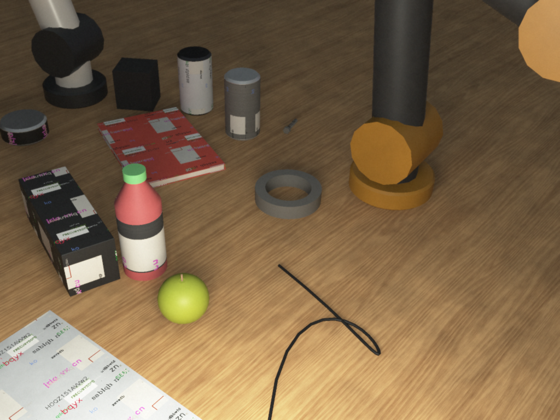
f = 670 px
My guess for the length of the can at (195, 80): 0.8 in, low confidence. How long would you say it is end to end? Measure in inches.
5.3 in.
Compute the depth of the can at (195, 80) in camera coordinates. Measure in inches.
51 in.
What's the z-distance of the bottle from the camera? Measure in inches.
35.1 in.
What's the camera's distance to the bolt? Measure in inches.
51.2 in.
